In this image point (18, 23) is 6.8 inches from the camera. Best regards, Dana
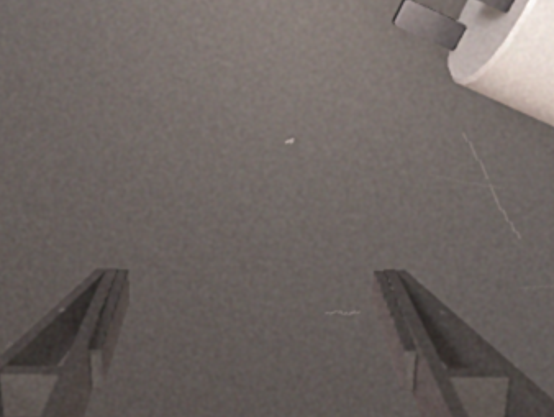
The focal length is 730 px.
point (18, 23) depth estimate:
6.8 inches
